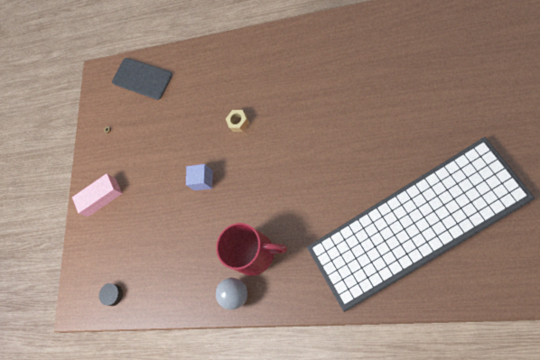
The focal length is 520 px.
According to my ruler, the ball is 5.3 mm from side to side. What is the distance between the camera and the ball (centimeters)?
90.4 cm, roughly.
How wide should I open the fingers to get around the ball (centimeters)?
I think there's been a mix-up: it looks like 5.3 cm, not 5.3 mm.
